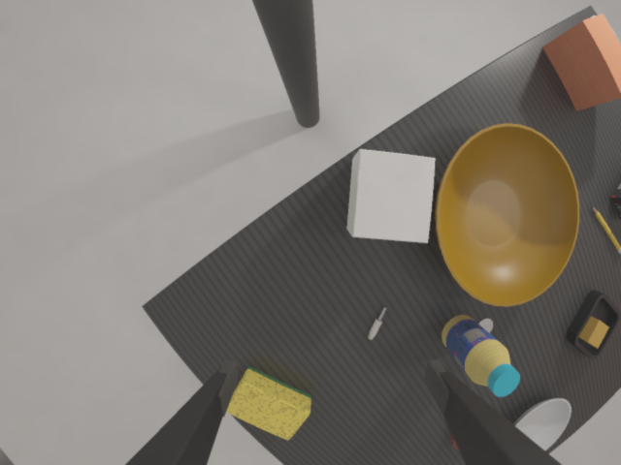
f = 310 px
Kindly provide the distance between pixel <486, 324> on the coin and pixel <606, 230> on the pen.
Approximately 0.247 metres
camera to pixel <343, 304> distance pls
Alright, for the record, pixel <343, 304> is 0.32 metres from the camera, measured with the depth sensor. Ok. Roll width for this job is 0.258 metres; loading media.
0.32 metres
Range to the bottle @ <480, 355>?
Approximately 0.236 metres
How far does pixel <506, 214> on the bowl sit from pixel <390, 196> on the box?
Approximately 0.163 metres
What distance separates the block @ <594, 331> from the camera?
Approximately 0.275 metres
